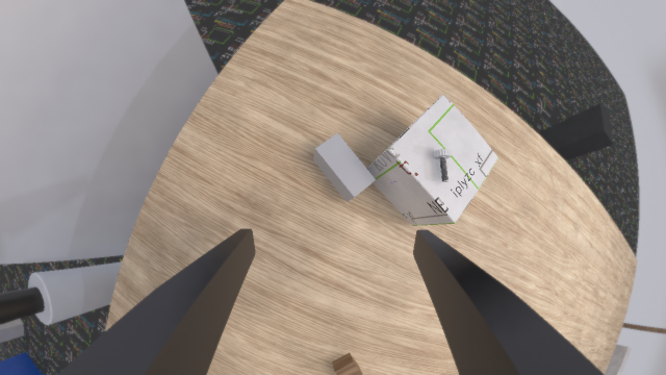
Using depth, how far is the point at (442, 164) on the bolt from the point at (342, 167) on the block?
~0.092 m
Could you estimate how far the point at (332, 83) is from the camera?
Close to 0.293 m.
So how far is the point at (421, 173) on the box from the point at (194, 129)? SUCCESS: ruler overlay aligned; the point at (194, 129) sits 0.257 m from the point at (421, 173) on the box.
It comes to 0.257 m.
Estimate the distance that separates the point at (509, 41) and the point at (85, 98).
I get 2.668 m.
